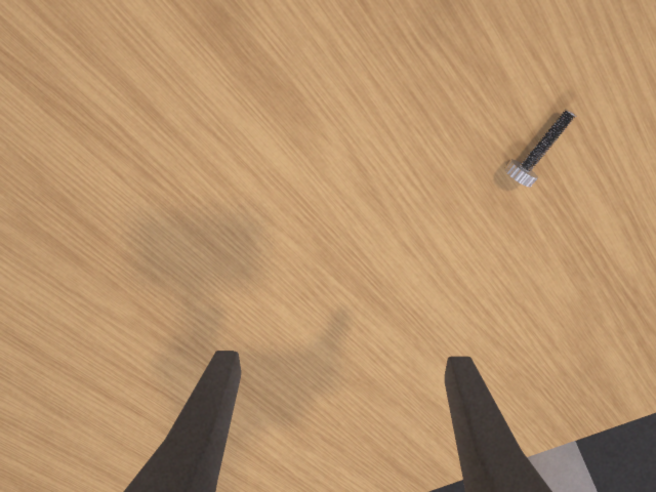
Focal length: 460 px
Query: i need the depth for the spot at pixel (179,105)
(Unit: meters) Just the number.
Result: 0.204
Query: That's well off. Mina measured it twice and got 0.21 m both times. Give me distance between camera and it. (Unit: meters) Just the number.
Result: 0.21
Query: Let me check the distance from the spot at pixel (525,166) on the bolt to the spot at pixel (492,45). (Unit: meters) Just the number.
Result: 0.055
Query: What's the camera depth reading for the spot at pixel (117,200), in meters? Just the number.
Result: 0.24
